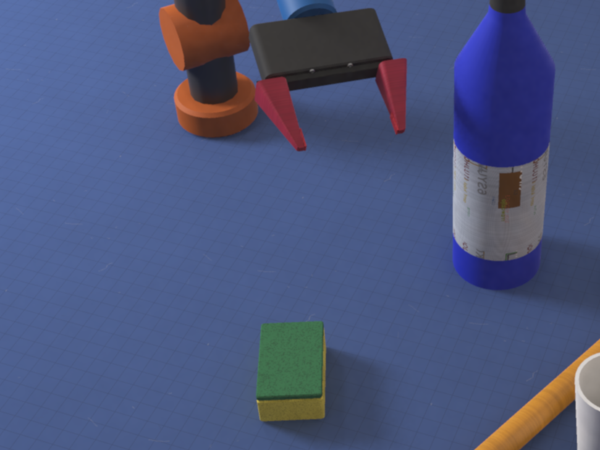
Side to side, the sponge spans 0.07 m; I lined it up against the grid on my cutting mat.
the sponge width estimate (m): 0.07
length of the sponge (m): 0.11
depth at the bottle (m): 1.22
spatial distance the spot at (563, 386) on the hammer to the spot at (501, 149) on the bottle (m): 0.25
